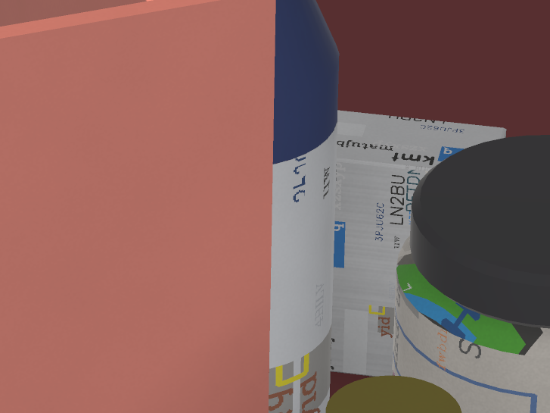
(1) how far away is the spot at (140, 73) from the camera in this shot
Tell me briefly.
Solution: 0.75 metres, roughly.
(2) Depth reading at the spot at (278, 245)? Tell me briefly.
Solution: Close to 0.93 metres.
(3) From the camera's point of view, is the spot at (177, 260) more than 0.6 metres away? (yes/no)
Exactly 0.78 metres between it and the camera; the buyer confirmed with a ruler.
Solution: Yes
